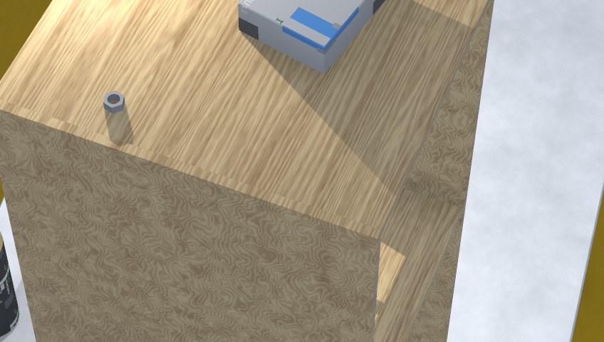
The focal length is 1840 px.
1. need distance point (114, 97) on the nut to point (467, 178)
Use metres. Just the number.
0.364
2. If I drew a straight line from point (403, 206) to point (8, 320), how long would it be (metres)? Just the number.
0.444
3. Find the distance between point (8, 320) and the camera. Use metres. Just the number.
1.747
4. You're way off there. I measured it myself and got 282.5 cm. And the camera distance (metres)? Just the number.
2.825
